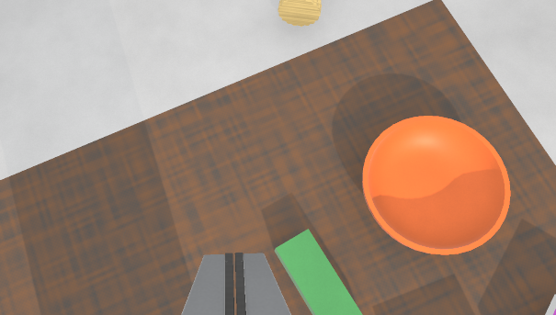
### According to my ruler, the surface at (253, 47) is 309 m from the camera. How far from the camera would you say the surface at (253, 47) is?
It looks closer to 309 mm, so I'd double-check that 309 m.

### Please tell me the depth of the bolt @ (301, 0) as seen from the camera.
about 290 mm

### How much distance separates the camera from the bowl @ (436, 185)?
about 279 mm

